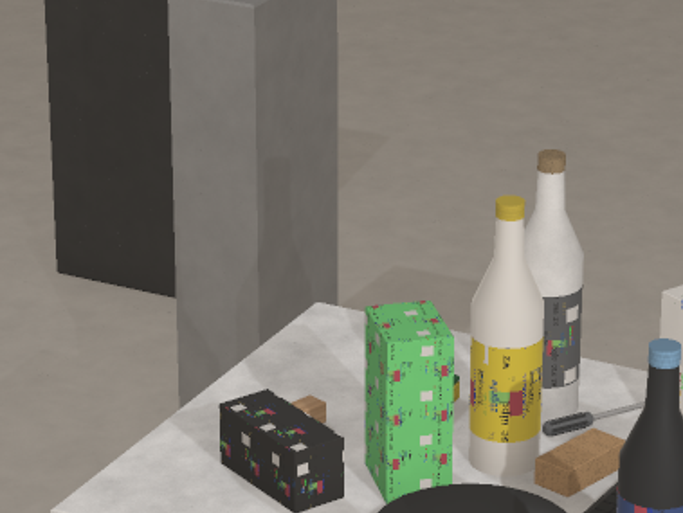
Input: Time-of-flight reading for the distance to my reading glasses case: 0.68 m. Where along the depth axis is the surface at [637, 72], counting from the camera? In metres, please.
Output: 6.19
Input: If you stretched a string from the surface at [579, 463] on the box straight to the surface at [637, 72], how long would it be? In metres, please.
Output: 3.25
